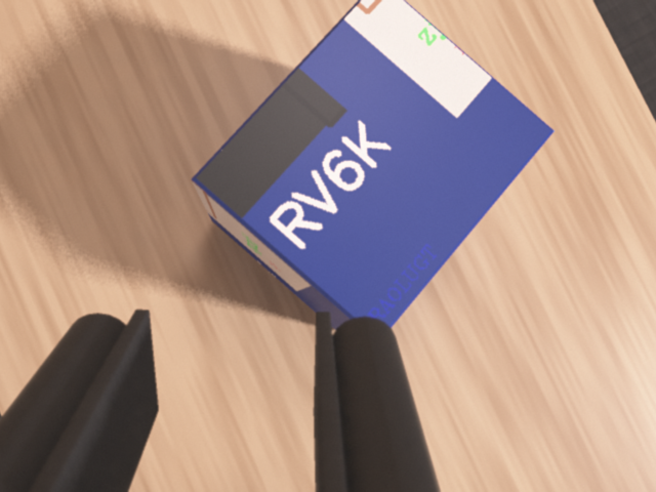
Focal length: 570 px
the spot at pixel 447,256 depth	12 cm
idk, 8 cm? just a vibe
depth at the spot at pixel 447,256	12 cm
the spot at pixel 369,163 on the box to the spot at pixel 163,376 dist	10 cm
